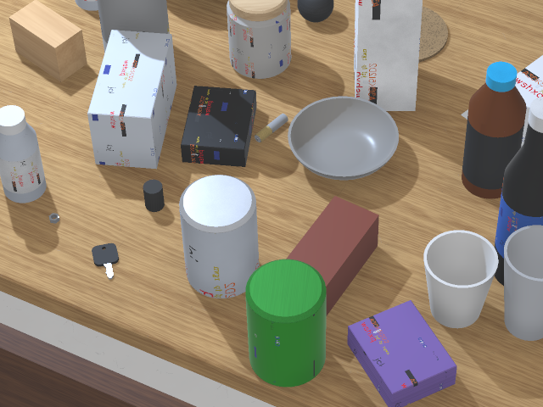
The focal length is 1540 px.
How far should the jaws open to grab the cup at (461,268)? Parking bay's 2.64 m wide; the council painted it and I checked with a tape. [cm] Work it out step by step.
Depth ≈ 147.5 cm
Edges: (426, 283), (494, 274)
Size in the image = √((494 − 426)² + (283 − 274)²) = 69 px
Physical size = depth × size in the image / focal length = 147.5 × 69 / 1540 = 6.6 cm
